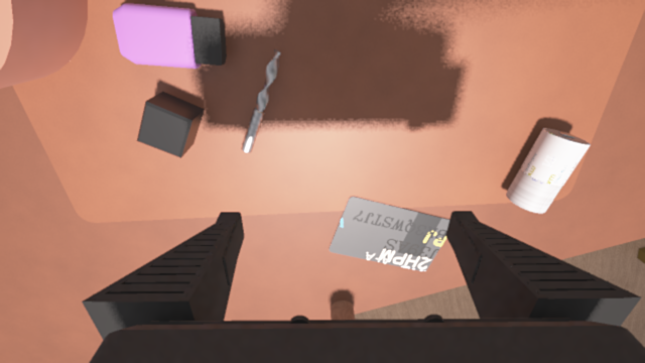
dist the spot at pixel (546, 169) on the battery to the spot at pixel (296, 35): 0.171 m.
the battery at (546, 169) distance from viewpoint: 0.195 m.
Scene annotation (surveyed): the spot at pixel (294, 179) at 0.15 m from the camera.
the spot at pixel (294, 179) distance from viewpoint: 0.15 m.
